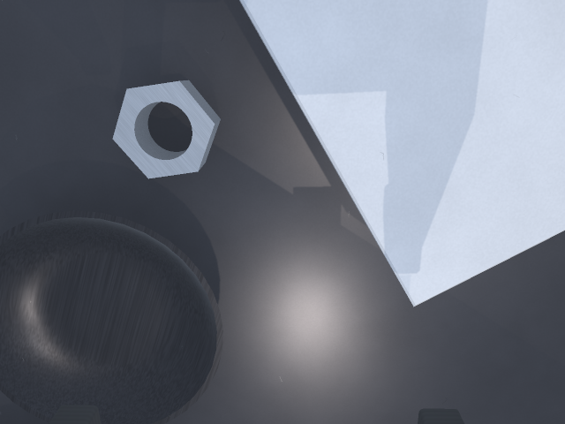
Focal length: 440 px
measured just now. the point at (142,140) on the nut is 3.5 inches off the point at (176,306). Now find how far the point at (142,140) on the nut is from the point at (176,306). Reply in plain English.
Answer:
According to the information above, 3.5 inches.
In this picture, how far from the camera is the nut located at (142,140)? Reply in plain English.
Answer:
Depth: 7.7 inches.
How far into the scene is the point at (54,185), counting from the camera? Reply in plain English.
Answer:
8.5 inches.
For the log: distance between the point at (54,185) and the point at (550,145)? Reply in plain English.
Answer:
8.3 inches
